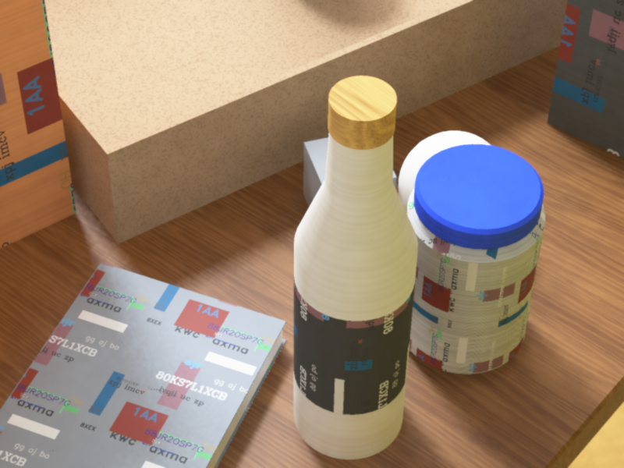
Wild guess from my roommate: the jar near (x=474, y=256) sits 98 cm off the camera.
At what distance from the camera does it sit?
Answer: 77.3 cm
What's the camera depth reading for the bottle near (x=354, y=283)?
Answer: 70.5 cm
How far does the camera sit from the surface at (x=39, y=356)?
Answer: 83.1 cm
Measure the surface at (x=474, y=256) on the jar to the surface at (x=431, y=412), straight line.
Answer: 10.5 cm
